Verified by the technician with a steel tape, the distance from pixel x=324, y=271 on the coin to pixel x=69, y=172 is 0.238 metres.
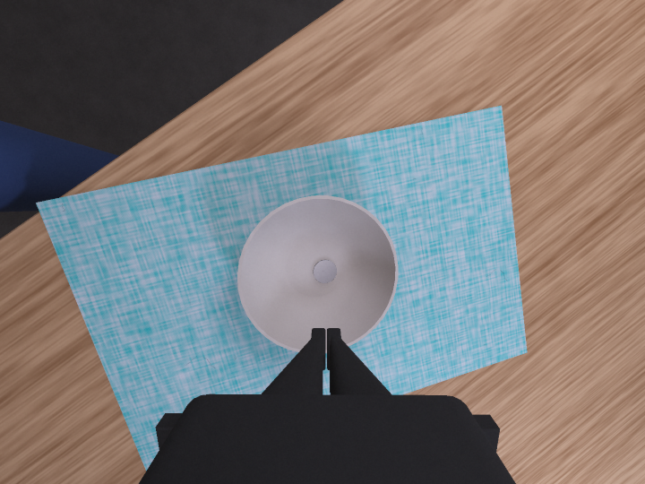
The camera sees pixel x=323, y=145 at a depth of 0.217 metres.
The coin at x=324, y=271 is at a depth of 0.226 metres.
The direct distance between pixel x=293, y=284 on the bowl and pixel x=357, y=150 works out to 0.122 metres.
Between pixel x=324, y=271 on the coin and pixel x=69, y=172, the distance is 0.238 metres.
